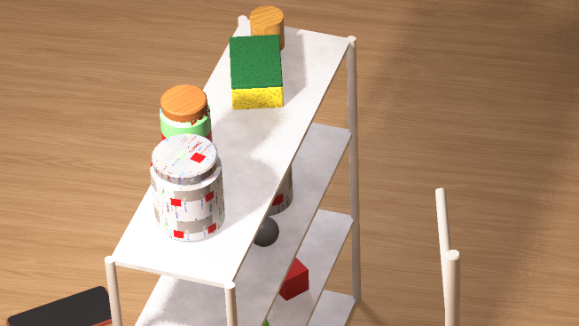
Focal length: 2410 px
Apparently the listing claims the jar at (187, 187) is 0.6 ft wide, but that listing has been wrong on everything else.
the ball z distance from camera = 10.2 ft
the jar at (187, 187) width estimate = 0.3 ft
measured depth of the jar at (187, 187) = 9.3 ft
